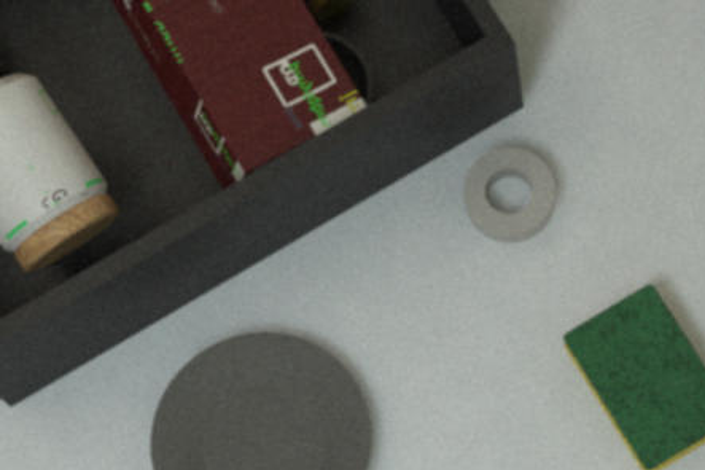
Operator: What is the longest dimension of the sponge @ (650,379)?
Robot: Probably 0.11 m.
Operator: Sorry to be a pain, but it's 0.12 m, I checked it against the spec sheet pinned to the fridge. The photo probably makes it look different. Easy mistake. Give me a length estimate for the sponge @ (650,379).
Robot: 0.12 m end to end.
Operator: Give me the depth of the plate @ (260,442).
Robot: 1.75 m from the camera.
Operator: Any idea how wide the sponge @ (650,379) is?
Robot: 0.08 m wide.
